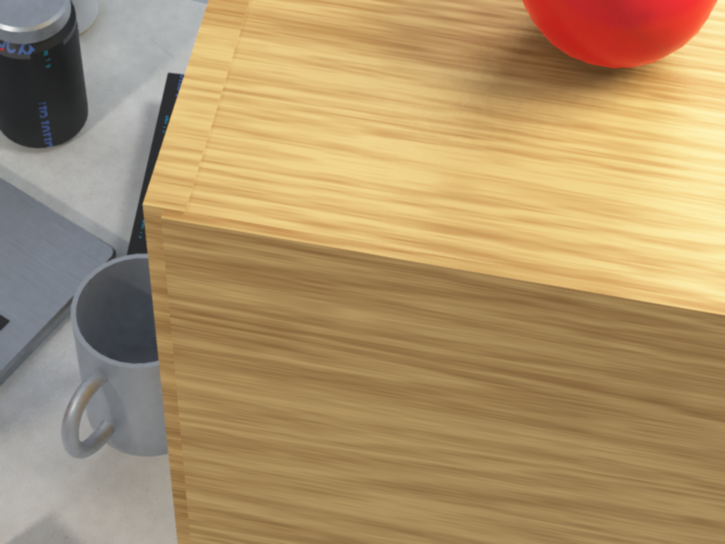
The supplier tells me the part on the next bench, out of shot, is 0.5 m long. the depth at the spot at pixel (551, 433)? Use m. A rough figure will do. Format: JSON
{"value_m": 0.68}
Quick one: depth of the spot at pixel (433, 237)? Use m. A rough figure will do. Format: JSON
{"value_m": 0.62}
